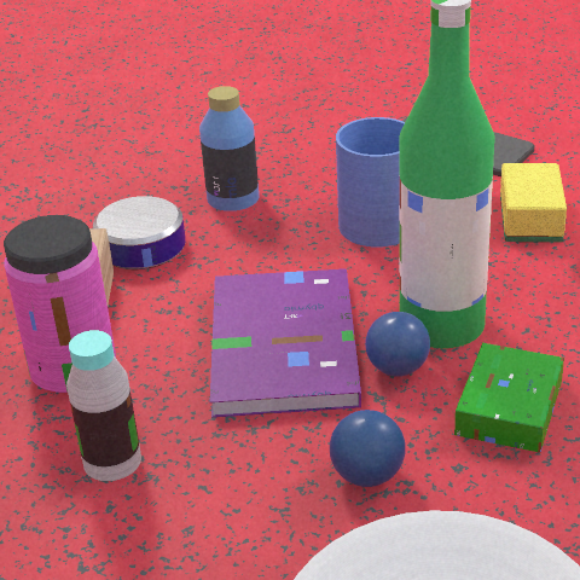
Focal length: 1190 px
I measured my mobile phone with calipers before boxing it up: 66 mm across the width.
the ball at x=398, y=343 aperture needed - 52 mm
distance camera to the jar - 921 mm
